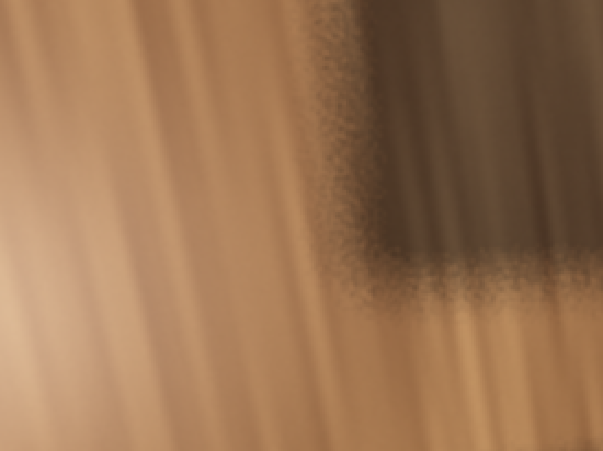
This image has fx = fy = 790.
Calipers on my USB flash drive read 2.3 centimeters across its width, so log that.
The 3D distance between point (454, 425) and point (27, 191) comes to 4.9 centimeters.
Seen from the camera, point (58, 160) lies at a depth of 8.9 centimeters.
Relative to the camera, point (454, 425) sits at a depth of 8.8 centimeters.
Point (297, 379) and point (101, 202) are 2.6 centimeters apart.
